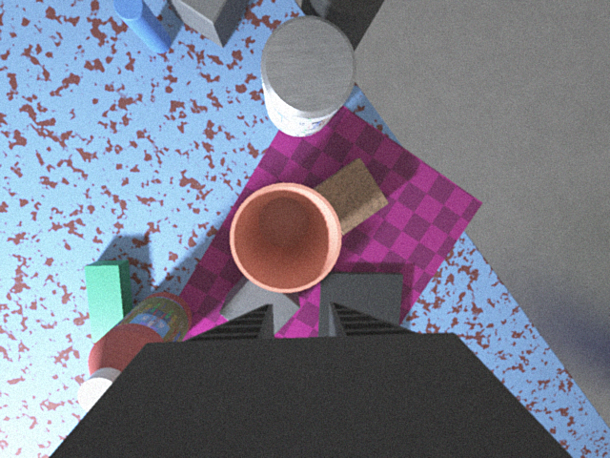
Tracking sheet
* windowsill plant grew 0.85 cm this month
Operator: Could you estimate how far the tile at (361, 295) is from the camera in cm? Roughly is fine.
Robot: approx. 38 cm
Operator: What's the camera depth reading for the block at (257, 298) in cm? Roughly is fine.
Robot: approx. 31 cm
